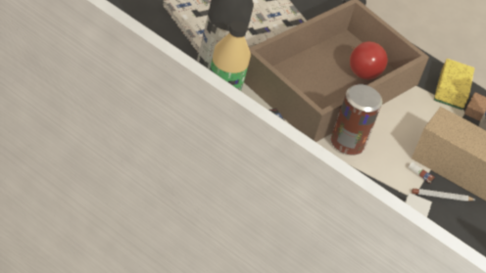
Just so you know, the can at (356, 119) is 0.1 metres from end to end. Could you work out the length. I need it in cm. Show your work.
Actual size ≈ 10.0 cm (given)
So the length is 10.0 cm.
